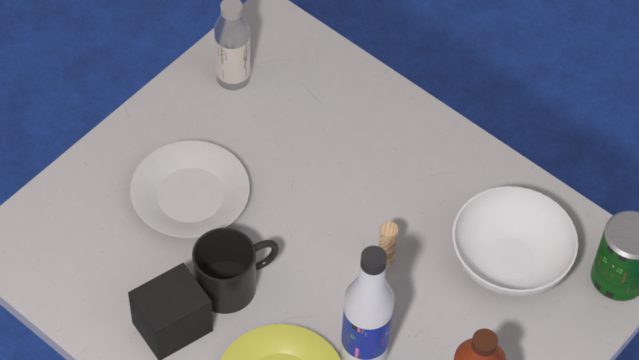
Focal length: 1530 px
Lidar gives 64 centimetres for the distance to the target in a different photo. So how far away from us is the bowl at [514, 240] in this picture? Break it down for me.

Physical size ≈ 16.4 cm
Edges: (453, 229), (576, 254)
Size in the image = sqrt((576 - 453)^2 + (254 - 229)^2) = 126 px
Depth = focal length * physical size / size in the image = 1530 * 16.4 / 126 = 199.1 cm
